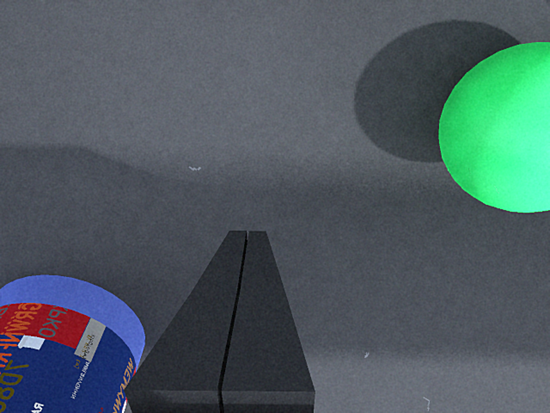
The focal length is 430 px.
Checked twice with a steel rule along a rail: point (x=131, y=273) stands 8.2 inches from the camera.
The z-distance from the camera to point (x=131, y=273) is 8.2 inches.
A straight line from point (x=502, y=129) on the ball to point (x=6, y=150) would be 6.9 inches long.
